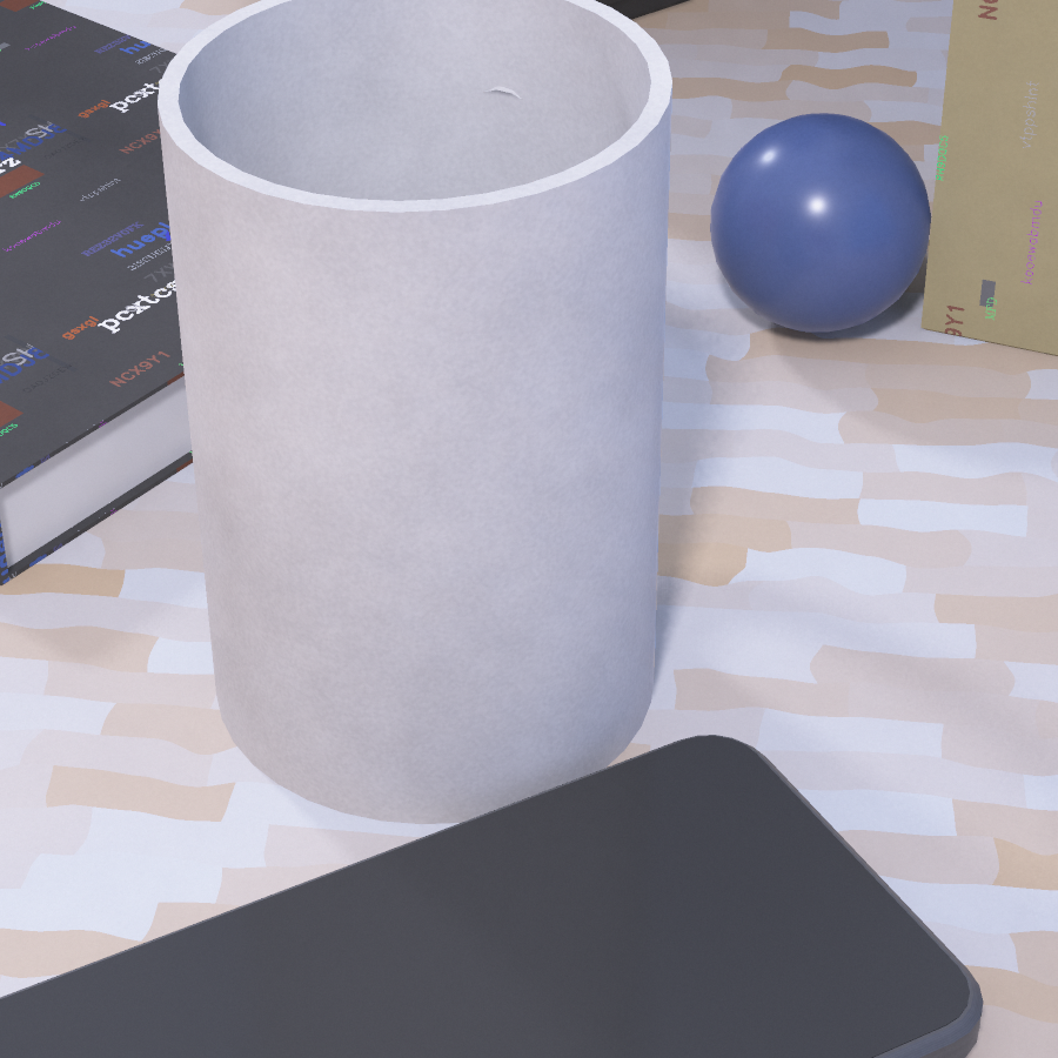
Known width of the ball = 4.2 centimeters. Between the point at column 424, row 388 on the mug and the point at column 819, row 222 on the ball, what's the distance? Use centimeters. 15.6 centimeters
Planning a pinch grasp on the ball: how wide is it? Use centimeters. 4.2 centimeters
